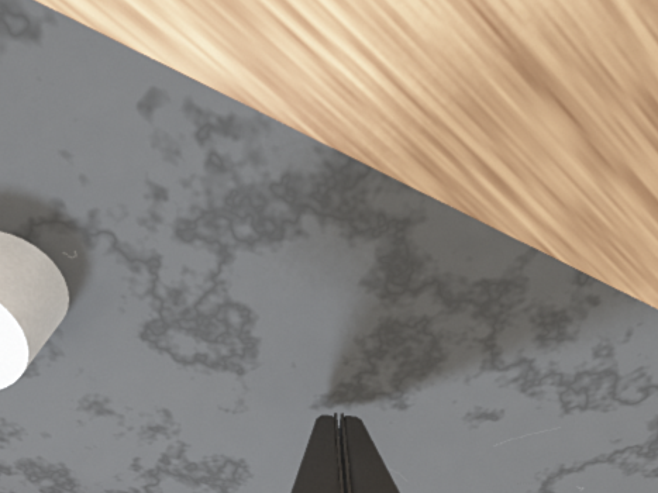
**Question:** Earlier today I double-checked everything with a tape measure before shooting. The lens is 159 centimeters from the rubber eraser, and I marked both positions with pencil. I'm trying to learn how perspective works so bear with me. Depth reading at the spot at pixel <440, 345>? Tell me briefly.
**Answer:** About 10 centimeters.

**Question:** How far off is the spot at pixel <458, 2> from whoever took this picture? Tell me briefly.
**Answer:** The camera is 7 centimeters from the spot at pixel <458, 2>.

